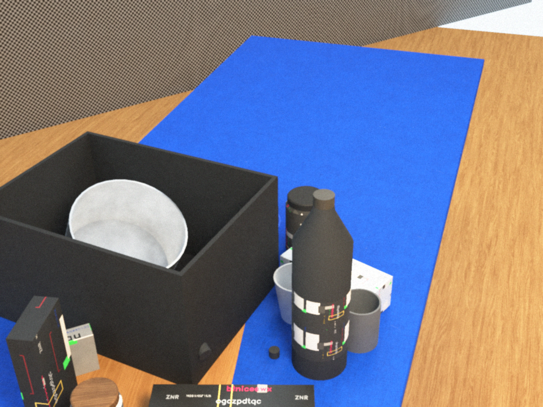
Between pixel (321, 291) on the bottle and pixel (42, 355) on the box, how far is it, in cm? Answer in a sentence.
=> The direct distance between pixel (42, 355) on the box and pixel (321, 291) on the bottle works out to 39 cm.
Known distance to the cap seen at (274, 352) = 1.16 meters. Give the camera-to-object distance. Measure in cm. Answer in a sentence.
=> The cap seen at (274, 352) is at a depth of 116 cm.
